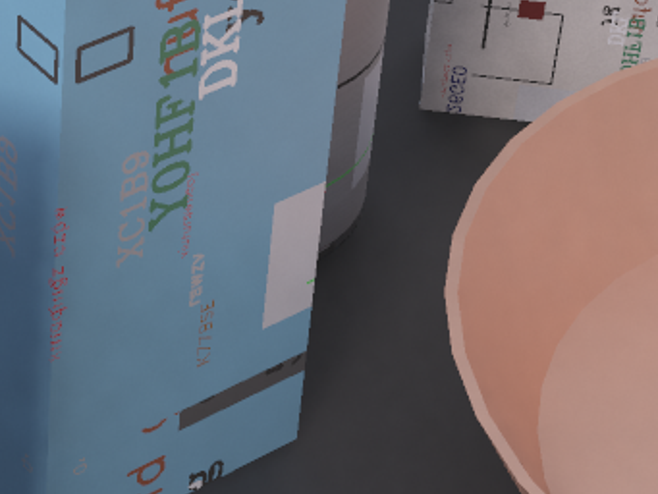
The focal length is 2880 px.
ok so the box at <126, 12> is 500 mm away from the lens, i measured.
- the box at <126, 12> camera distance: 500 mm.
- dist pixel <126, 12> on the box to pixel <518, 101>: 216 mm.
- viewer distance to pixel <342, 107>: 626 mm.
